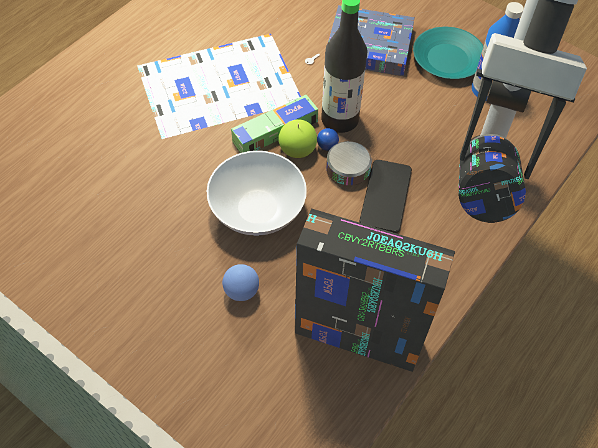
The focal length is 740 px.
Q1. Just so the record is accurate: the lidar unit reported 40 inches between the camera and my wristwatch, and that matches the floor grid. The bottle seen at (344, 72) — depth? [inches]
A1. It's 52.5 inches away.

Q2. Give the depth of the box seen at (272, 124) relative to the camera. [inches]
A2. It's about 56.4 inches away.

